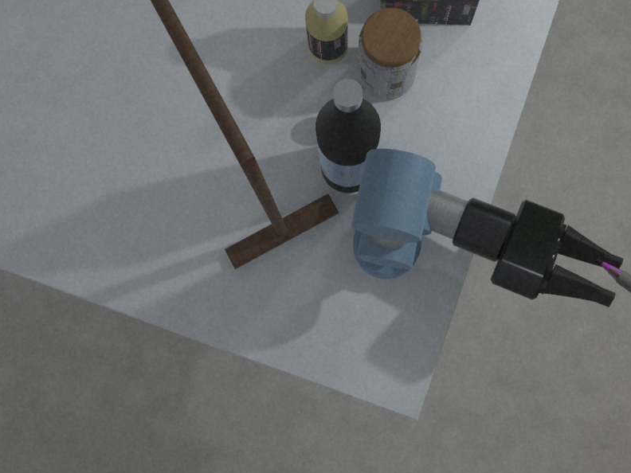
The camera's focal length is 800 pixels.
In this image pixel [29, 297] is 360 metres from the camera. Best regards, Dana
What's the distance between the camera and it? About 1.801 metres, going by the photo. Is 360 metres a typo?
